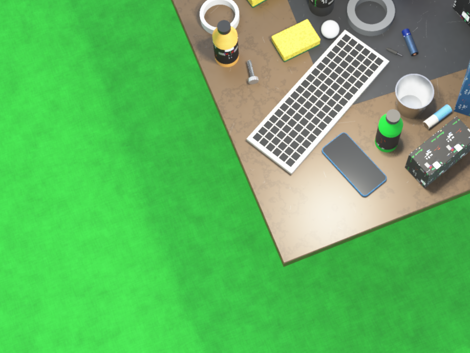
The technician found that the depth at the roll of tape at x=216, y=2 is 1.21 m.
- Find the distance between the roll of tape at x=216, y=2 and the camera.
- 1.21 m.
